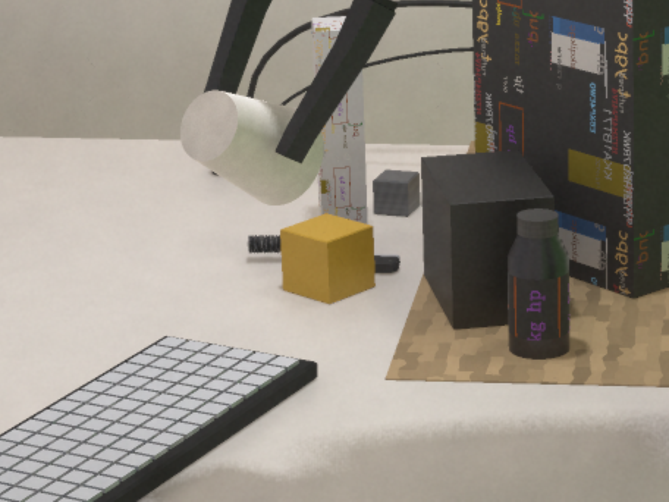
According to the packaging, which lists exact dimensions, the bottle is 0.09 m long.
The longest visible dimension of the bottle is 0.09 m.
